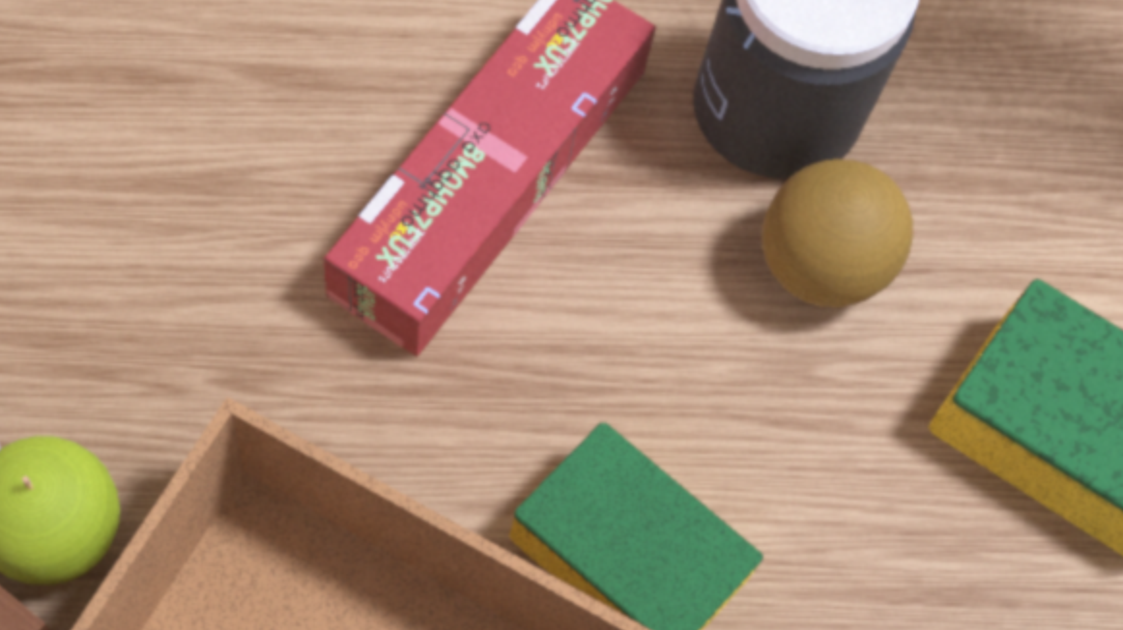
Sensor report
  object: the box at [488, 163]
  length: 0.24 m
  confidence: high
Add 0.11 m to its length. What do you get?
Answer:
0.35 m
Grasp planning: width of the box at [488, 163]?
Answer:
0.073 m
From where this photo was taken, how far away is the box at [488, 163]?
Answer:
0.937 m
